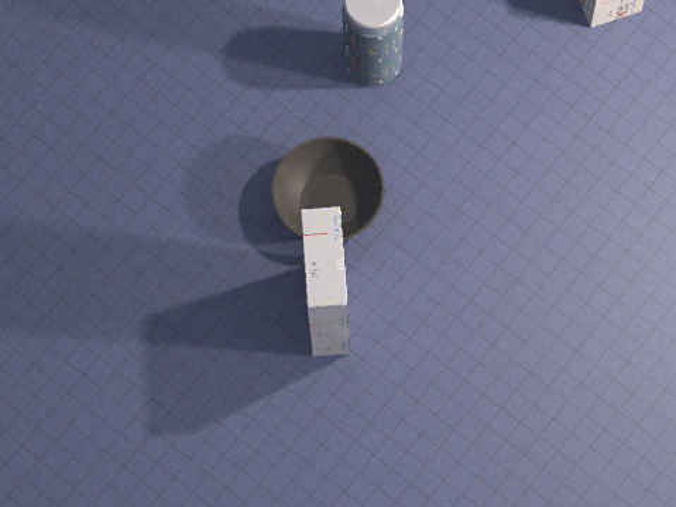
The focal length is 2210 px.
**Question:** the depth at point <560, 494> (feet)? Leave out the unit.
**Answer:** 7.3

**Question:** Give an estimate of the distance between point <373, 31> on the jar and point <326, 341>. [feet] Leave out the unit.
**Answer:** 1

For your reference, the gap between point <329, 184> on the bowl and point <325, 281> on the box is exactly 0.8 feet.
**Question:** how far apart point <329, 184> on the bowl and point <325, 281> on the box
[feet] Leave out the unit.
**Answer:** 0.8

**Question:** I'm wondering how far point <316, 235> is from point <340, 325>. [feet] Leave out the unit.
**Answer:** 0.3

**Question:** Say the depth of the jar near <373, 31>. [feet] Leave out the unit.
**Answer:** 7.7

